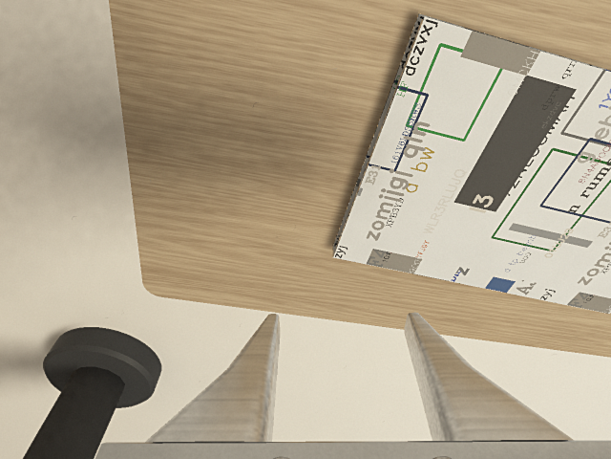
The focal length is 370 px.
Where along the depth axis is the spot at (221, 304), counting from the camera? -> approx. 27.8 cm
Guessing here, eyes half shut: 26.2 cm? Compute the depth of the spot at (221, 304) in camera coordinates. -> approx. 27.8 cm
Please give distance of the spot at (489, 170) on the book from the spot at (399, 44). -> approx. 8 cm
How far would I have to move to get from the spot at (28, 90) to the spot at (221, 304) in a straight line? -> approx. 17.4 cm
